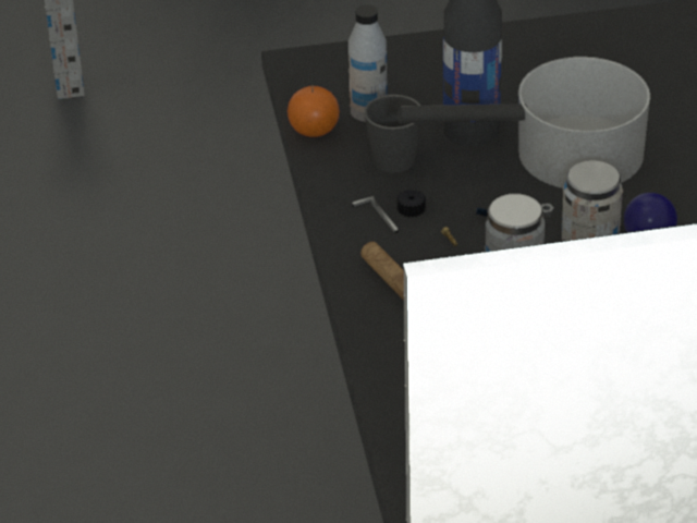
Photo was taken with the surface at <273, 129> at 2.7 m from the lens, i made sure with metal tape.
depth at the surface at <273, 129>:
2.7 m
